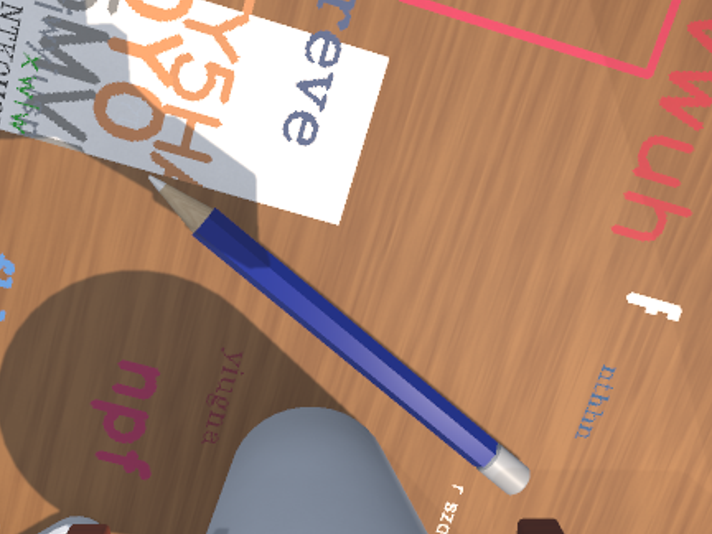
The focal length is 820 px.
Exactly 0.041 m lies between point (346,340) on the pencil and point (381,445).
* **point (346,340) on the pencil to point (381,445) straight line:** 0.041 m
